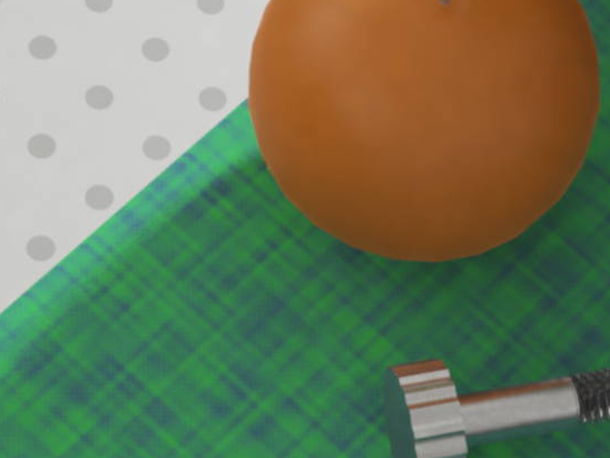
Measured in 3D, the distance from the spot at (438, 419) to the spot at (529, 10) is 9 cm.
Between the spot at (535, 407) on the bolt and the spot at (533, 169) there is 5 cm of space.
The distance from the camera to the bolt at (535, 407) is 65 cm.
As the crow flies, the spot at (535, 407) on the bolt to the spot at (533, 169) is 5 cm.
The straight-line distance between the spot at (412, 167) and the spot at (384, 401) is 6 cm.
